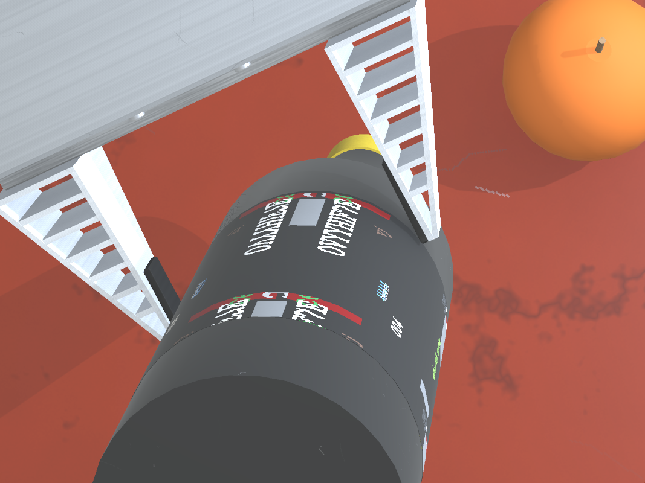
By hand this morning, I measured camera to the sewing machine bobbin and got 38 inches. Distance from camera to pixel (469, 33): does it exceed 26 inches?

Yep

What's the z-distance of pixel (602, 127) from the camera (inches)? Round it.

32 inches

